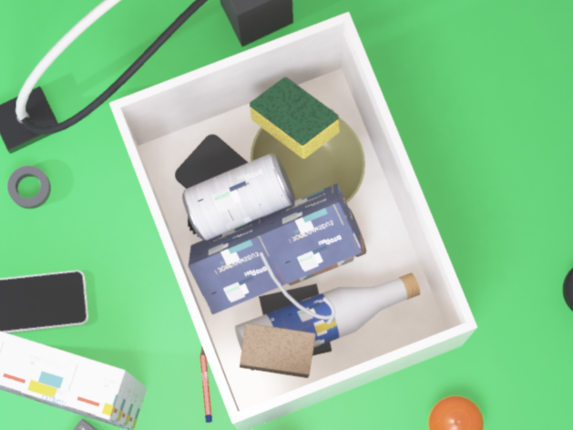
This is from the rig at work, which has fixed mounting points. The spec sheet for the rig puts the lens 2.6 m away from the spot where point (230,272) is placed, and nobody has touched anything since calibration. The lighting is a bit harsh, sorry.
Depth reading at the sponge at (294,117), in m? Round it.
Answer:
2.6 m.
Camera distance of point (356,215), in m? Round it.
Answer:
2.8 m.
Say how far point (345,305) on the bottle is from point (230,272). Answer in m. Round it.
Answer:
0.2 m.
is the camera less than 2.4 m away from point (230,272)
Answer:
Nope.
